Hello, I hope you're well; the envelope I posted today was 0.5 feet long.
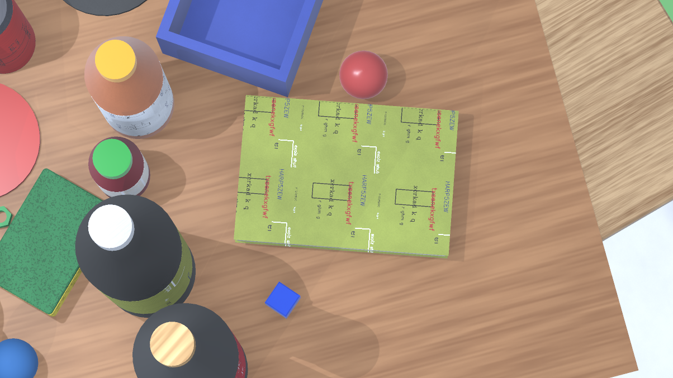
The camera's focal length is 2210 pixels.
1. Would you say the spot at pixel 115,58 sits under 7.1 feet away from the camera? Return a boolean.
true
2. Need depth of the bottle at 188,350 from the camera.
4.9 feet
